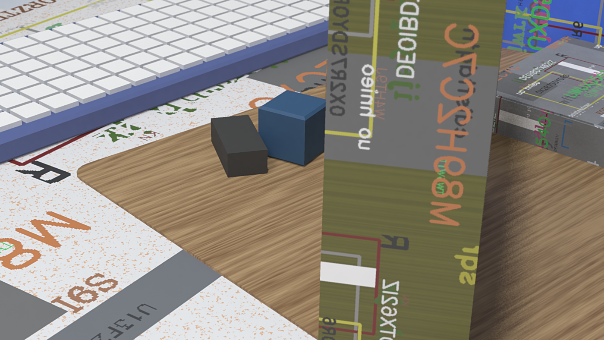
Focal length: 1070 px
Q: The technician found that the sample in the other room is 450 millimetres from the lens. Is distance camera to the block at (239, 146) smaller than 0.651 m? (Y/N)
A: Y.
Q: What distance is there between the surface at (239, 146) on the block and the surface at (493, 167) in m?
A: 0.138 m.
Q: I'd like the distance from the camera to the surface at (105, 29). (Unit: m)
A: 0.716 m.
